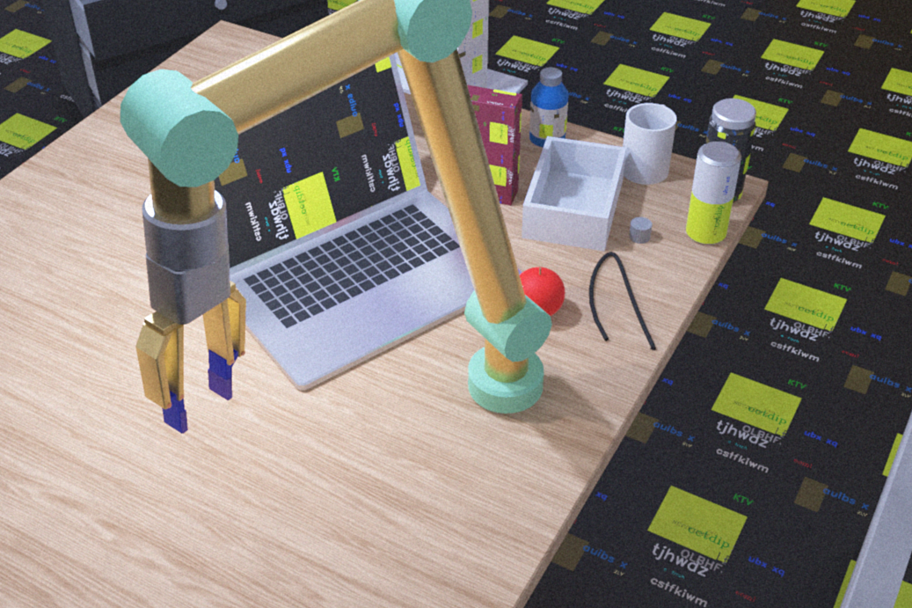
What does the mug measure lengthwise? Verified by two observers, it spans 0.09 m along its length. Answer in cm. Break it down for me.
True span = 9.0 cm (as stated)
No estimate is needed, so the answer is 9.0 cm.
